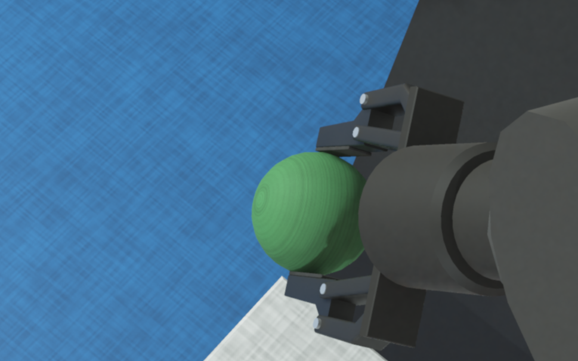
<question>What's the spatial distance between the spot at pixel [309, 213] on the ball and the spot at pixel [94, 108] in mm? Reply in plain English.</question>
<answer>Approximately 1044 millimetres.</answer>
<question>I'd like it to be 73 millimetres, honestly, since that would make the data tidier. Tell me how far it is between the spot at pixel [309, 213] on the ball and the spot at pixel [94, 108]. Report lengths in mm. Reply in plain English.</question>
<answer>My estimate is 1044 millimetres.</answer>
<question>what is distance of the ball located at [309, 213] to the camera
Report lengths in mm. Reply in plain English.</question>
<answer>I'd say 697 millimetres.</answer>
